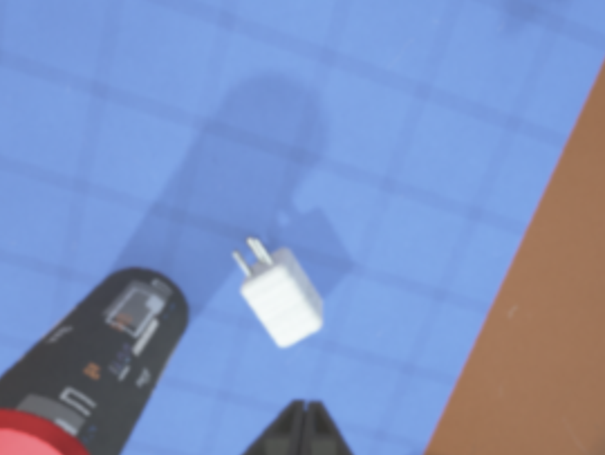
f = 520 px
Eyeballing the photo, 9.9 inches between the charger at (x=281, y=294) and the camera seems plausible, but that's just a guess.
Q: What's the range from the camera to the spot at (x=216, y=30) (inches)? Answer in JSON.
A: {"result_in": 10.1}
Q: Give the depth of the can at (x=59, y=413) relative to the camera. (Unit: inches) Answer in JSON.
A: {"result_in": 6.7}
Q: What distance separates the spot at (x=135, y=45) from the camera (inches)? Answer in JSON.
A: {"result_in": 10.2}
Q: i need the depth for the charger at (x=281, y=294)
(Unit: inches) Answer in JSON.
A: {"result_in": 10.1}
